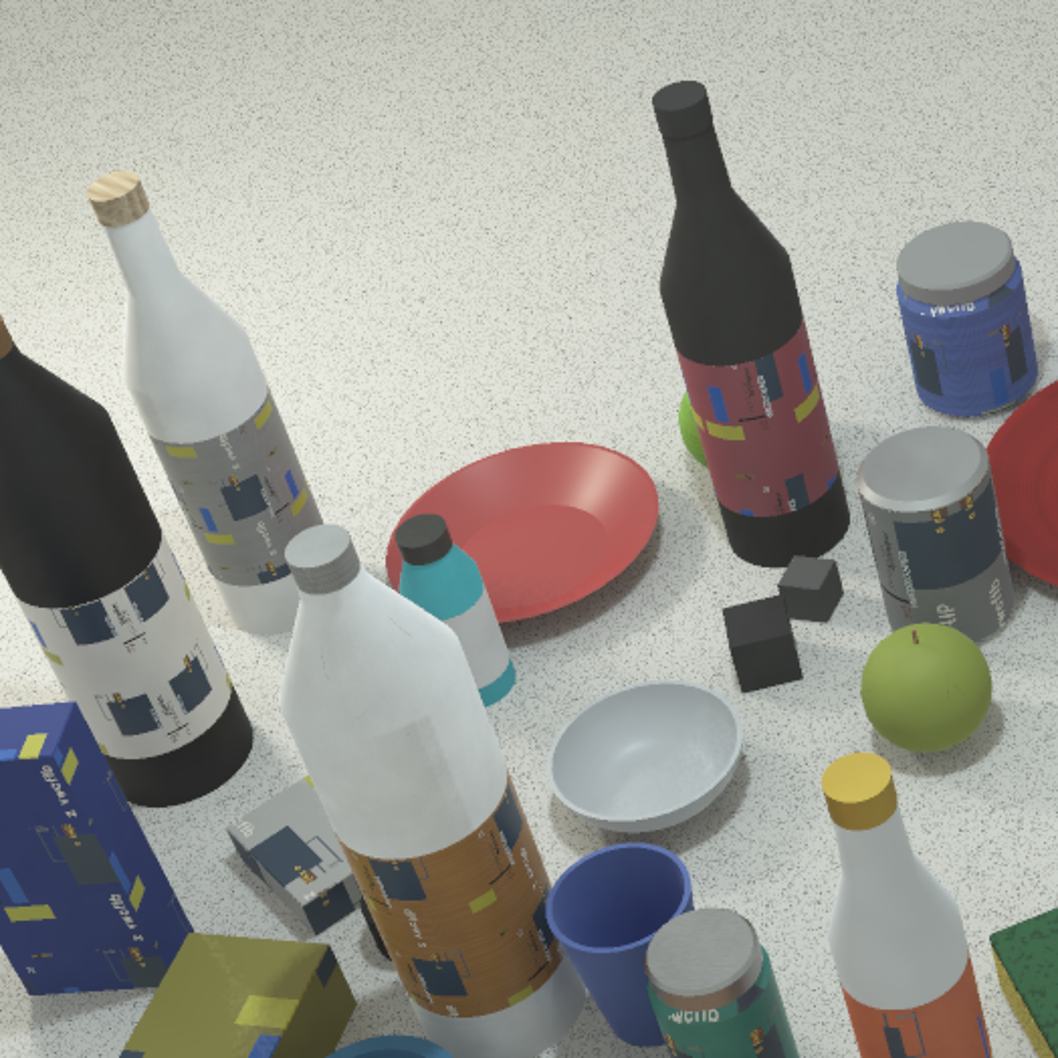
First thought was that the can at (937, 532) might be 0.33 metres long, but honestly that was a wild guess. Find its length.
About 0.11 metres.
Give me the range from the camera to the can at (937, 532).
The depth is 1.47 metres.
